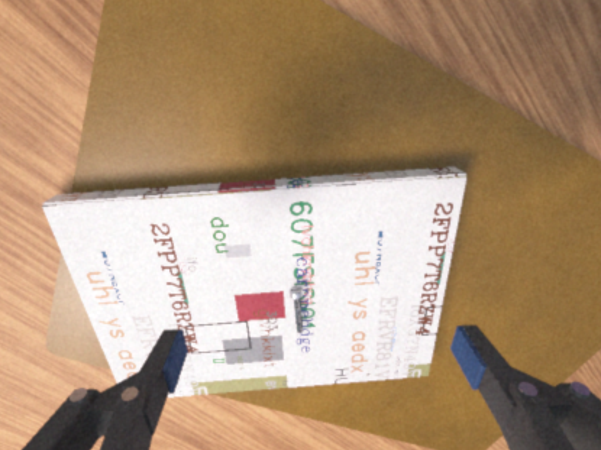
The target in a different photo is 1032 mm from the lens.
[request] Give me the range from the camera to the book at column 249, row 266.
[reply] It's about 179 mm away.
